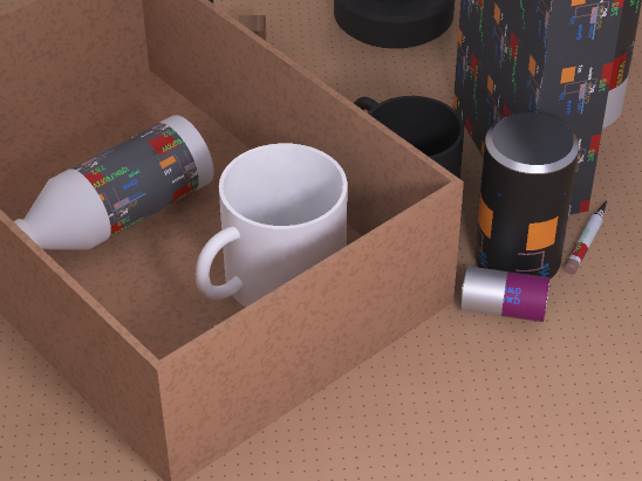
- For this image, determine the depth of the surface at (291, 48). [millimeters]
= 1319
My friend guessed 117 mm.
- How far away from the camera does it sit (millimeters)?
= 1319
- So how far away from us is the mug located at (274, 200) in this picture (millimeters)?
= 1116
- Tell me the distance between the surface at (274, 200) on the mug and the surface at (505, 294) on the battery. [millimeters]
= 191
